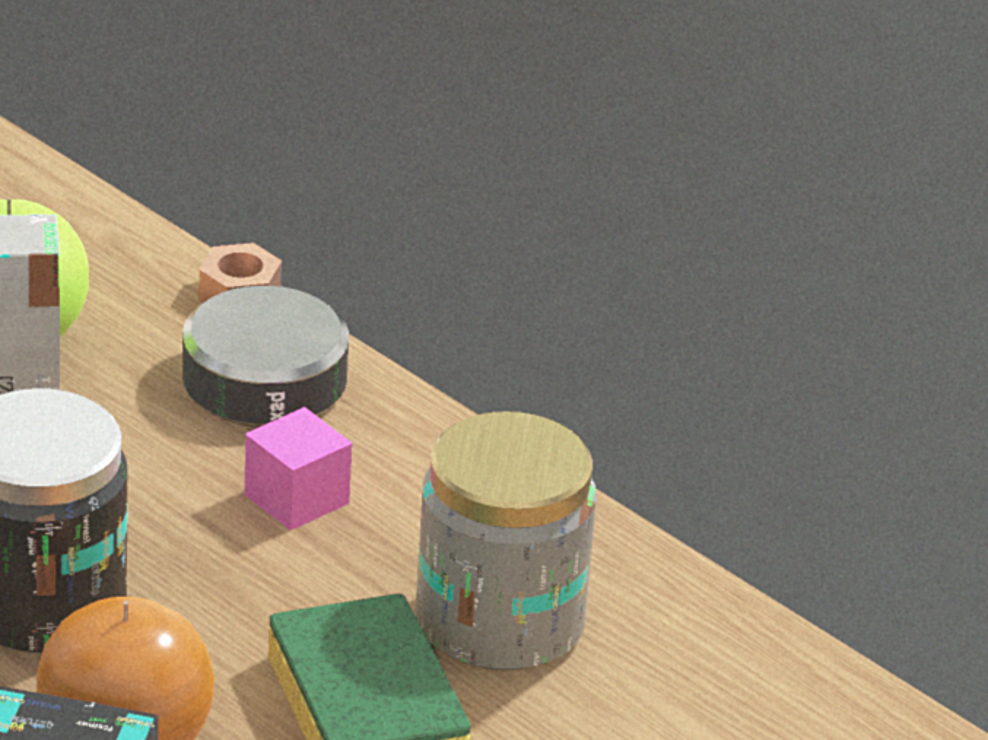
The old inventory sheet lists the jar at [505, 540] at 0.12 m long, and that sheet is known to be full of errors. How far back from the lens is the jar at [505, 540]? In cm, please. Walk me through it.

Actual span ≈ 12.1 cm
Opposite edges: (498, 669), (514, 411)
Span in pixels = √((514 - 498)² + (669 - 411)²) = 258 px
Focal length ≈ 4260 px
Distance from the camera = focal length × actual span / span in pixels = 4260 × 12.1 / 258 = 199.8 cm
